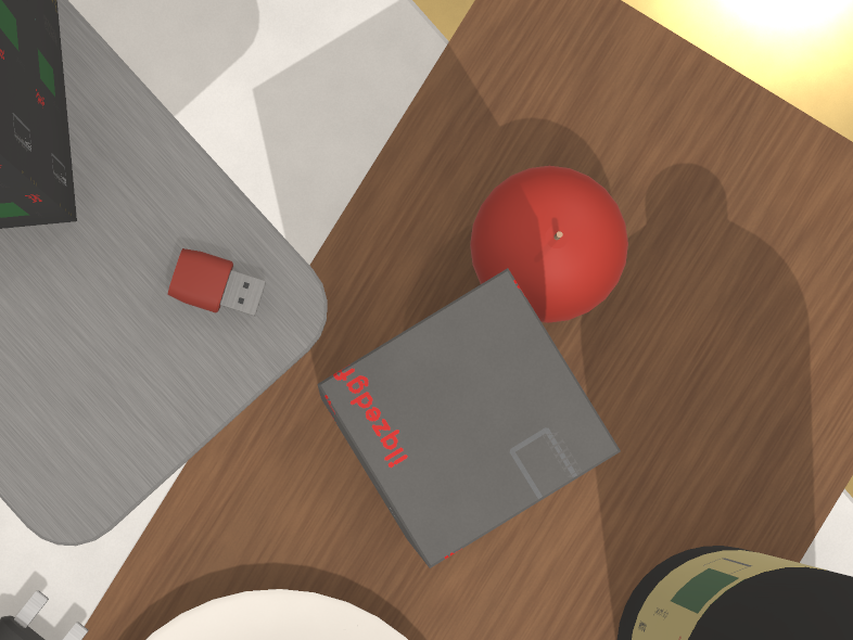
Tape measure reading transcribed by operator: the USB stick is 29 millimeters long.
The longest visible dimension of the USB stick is 29 millimeters.
